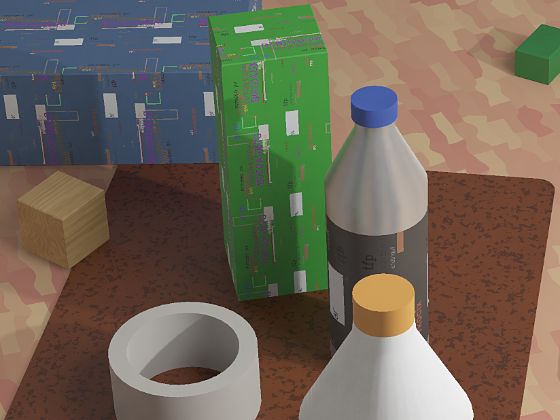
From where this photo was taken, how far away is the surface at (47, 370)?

around 146 centimetres

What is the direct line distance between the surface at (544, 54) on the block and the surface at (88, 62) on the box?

around 38 centimetres

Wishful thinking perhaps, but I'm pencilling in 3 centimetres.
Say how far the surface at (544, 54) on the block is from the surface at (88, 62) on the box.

around 38 centimetres

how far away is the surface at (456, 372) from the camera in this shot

around 144 centimetres

